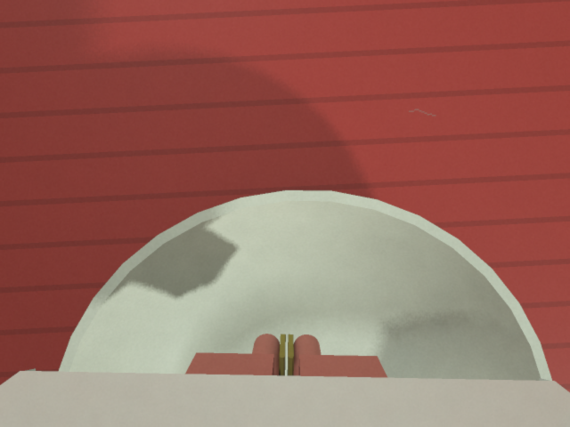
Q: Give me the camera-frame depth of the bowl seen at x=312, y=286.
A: 6.7 in
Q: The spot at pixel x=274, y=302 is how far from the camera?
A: 6.7 in
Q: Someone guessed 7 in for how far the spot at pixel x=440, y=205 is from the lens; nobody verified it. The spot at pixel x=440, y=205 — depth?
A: 6.8 in
